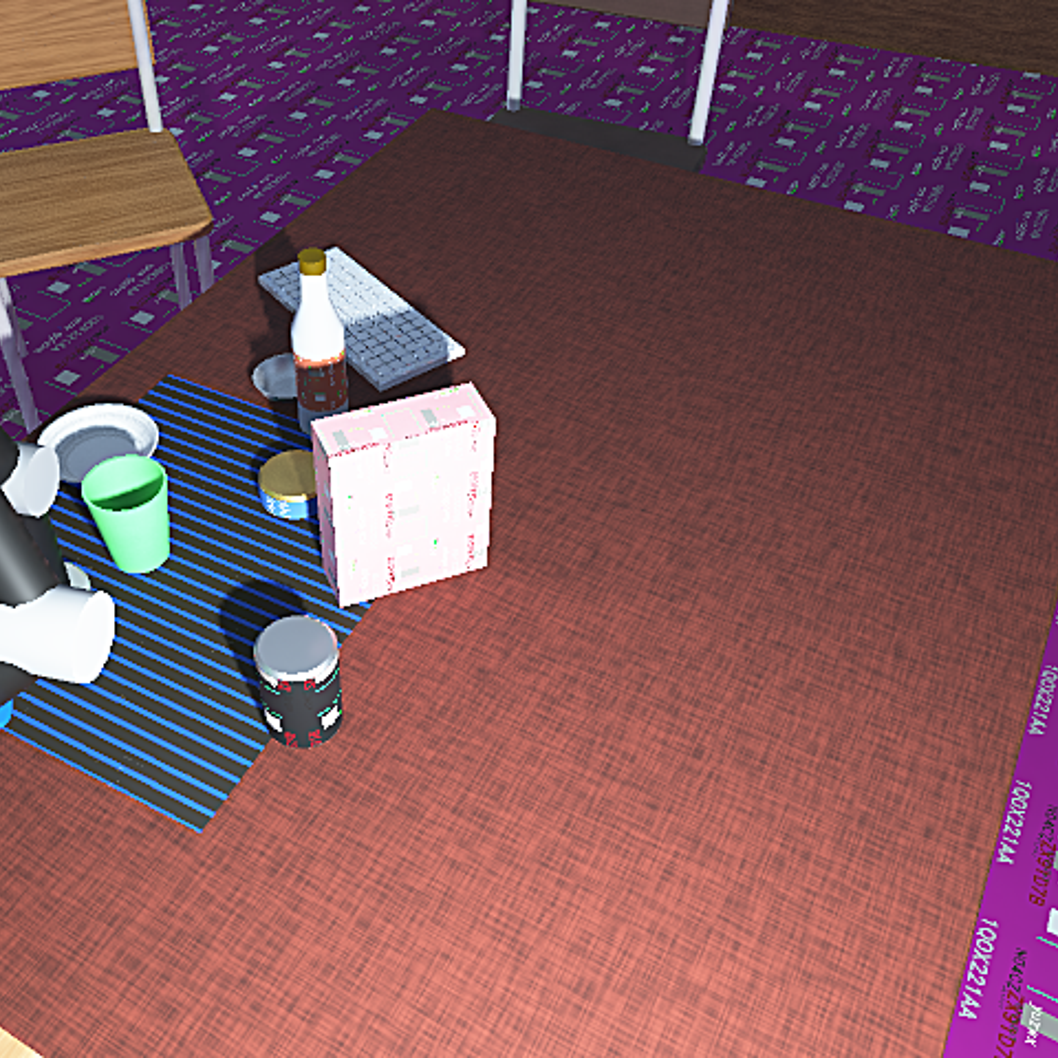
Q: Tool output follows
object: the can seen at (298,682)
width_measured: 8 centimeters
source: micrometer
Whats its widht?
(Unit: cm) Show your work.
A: Real size = 8.0 cm (your figure)
There's nothing to calculate: the width is 8.0 cm.
